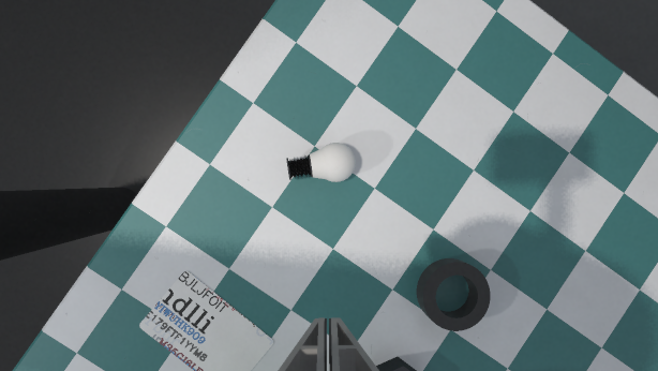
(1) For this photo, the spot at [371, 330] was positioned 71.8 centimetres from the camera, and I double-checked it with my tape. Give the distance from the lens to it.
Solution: That's 71.8 centimetres.
